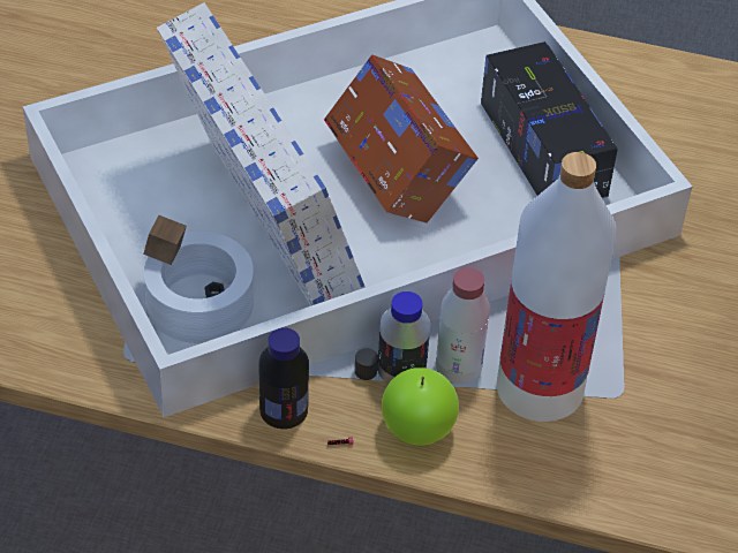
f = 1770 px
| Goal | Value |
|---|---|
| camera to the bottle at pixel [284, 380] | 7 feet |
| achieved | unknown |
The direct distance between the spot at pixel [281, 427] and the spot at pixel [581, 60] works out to 2 feet.
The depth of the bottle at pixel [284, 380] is 5 feet.
